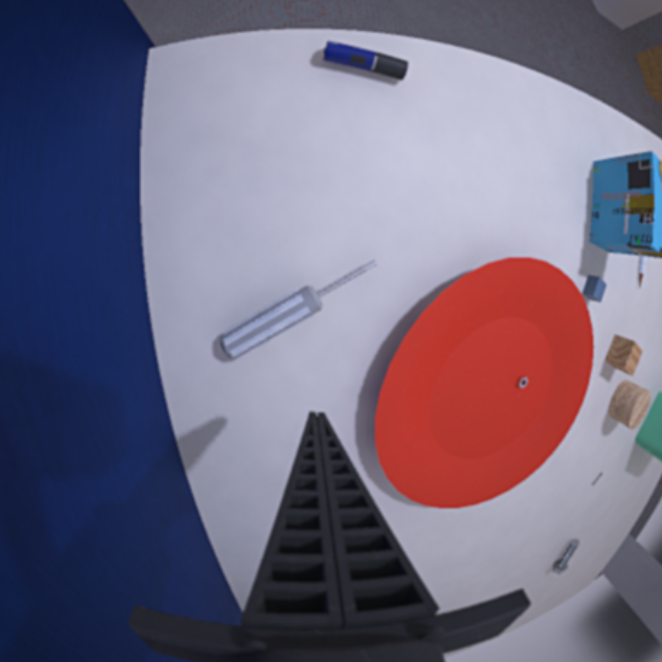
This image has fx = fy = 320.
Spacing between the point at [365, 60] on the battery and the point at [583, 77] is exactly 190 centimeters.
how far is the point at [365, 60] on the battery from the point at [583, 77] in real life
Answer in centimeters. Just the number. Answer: 190
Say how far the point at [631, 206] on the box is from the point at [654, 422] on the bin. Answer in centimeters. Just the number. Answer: 42.3
